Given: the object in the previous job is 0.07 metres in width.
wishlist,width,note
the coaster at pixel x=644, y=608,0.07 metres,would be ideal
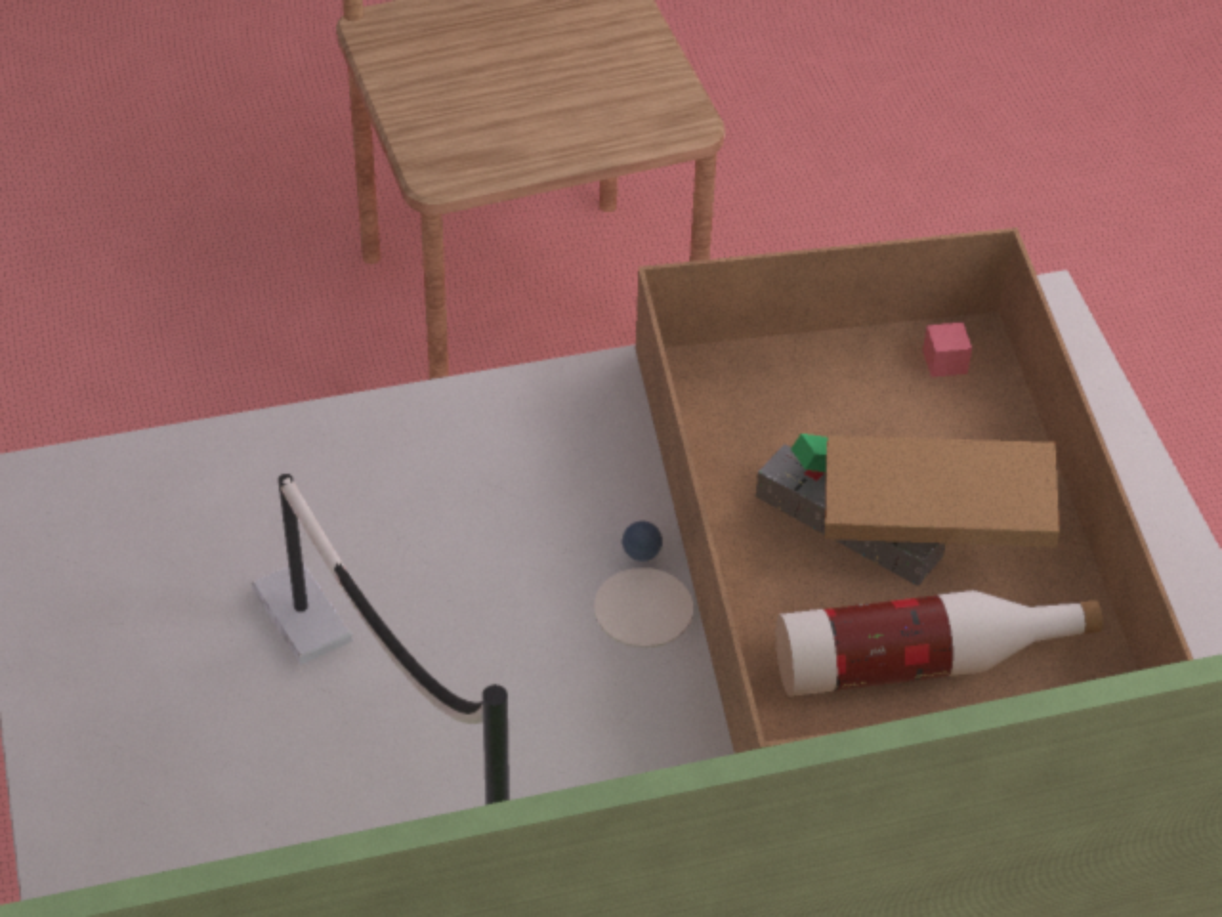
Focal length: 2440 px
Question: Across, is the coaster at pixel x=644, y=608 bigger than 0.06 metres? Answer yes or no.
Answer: Yes.

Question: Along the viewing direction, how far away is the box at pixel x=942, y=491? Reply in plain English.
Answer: Around 2.31 metres.

